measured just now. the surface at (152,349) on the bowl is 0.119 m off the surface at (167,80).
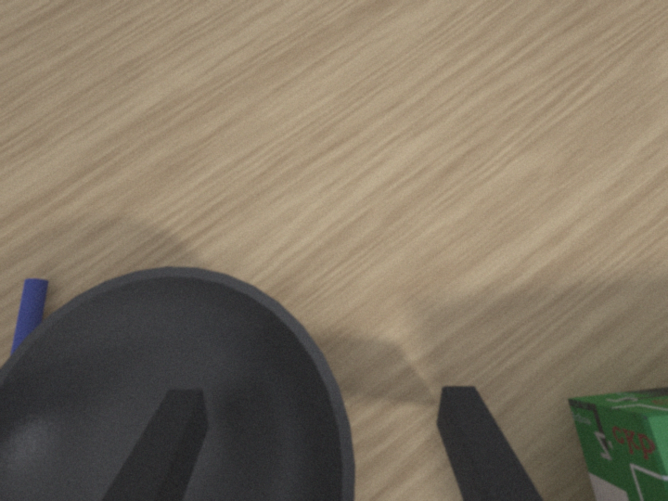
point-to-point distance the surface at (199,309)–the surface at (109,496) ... 0.054 m
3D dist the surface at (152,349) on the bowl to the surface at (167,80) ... 0.119 m
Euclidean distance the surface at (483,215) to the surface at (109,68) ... 0.18 m
